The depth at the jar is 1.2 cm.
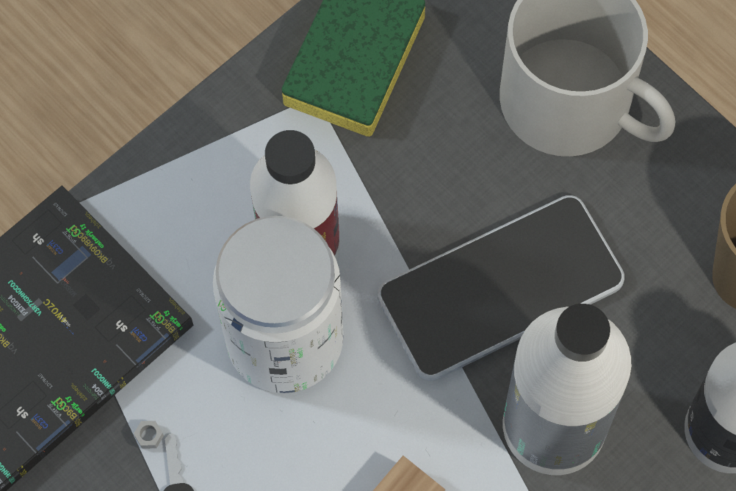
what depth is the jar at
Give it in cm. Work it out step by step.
1.2 cm can't be right, so I'll go by the picture.
Actual span ≈ 7.4 cm
Endpoints: (218, 308), (341, 300)
Apparent span = √((341 − 218)² + (308 − 300)²) = 123 px
Focal length ≈ 1950 px
Depth = focal length × actual span / apparent span = 1950 × 7.4 / 123 = 117.3 cm
